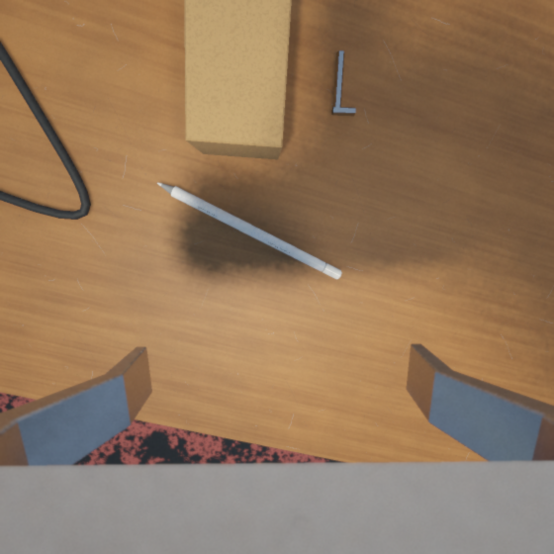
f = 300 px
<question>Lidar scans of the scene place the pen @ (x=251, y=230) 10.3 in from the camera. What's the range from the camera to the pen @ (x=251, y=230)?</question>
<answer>10.3 in.</answer>
